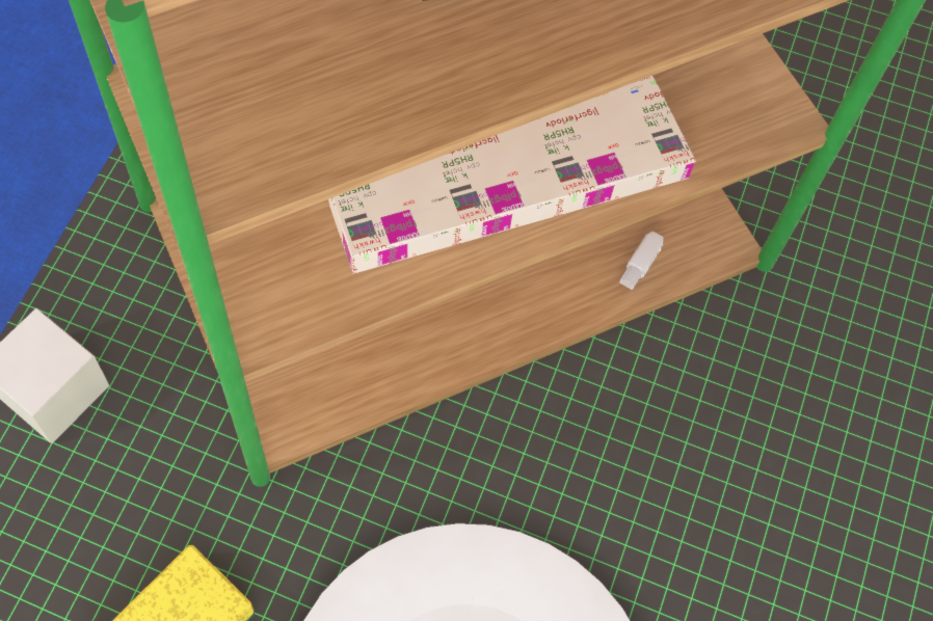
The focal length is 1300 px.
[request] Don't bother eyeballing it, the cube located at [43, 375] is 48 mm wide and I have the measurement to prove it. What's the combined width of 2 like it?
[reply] 96 mm
